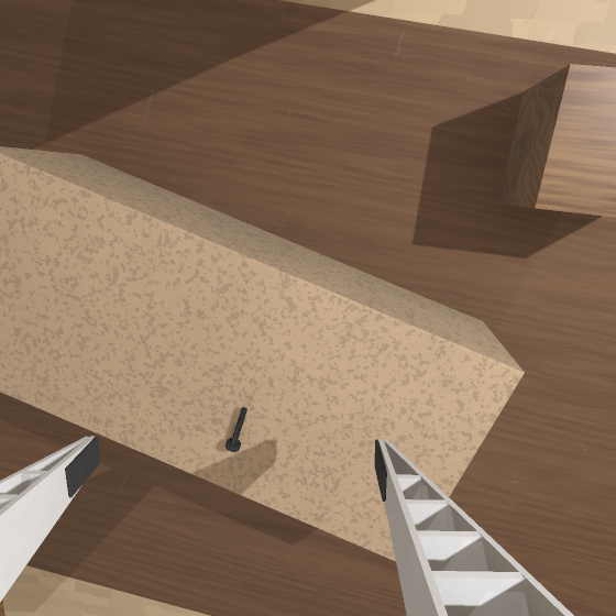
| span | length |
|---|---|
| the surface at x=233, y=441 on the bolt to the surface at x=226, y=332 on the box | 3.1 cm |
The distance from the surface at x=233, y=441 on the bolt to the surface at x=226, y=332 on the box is 3.1 cm.
